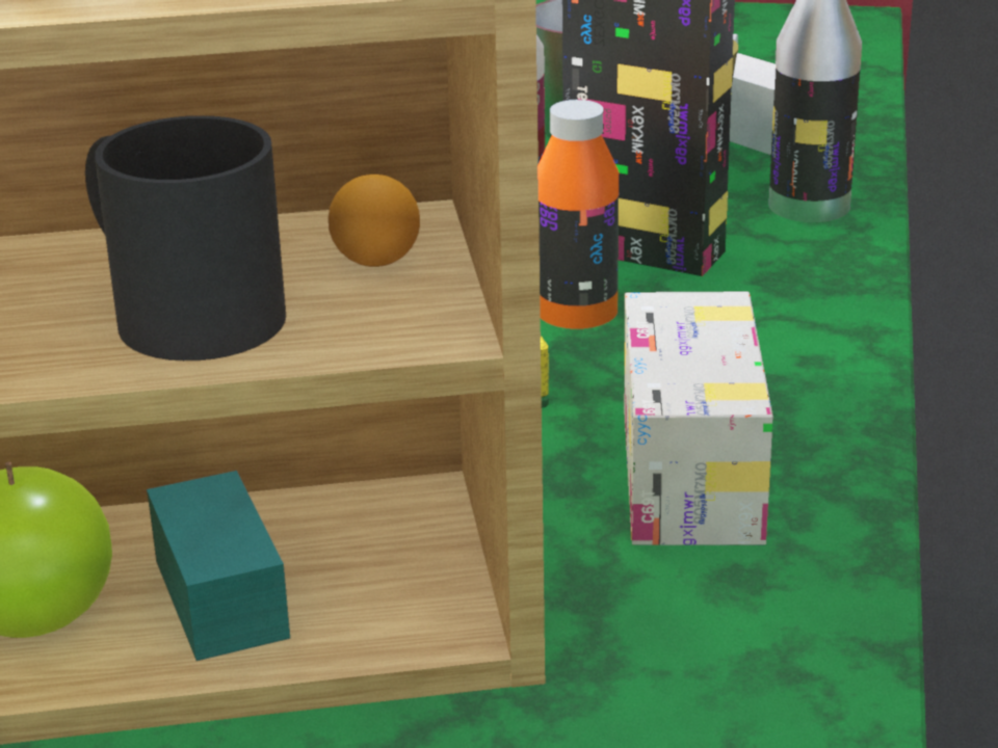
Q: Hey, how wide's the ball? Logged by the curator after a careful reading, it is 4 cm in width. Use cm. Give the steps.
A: Physical span = 4.0 cm, as given
No estimate is needed, so the answer is 4.0 cm.
